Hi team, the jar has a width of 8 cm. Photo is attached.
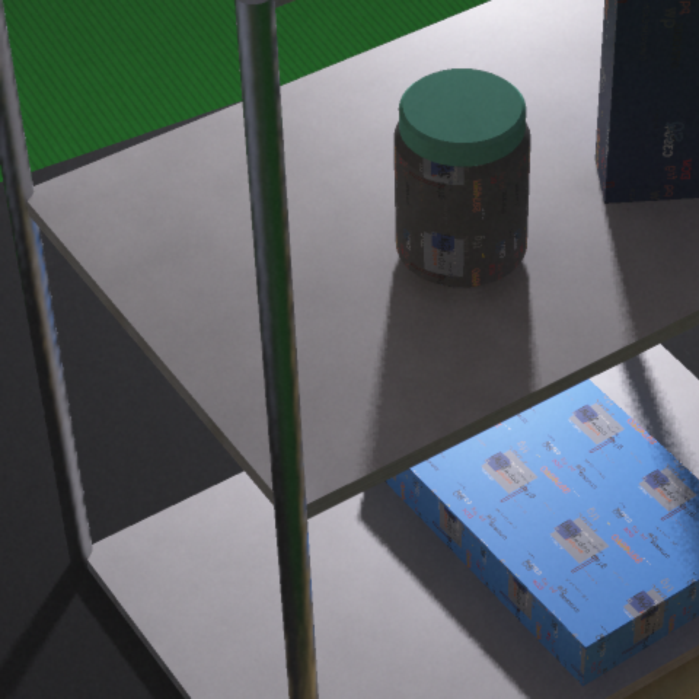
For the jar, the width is 8 cm.
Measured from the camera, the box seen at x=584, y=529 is 168 cm away.
